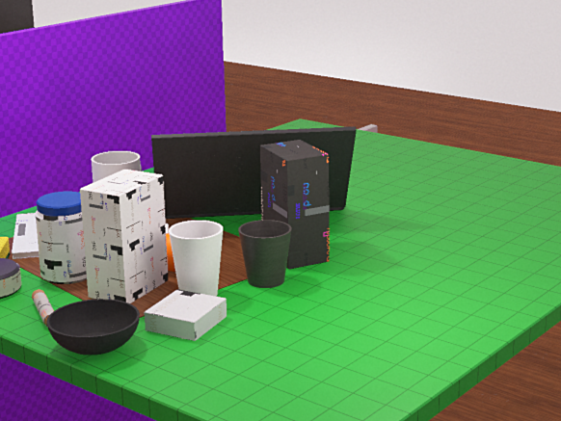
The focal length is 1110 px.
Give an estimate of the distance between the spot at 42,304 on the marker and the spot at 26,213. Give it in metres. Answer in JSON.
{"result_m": 0.45}
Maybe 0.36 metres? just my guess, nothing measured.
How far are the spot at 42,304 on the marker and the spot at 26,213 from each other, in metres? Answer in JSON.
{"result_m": 0.45}
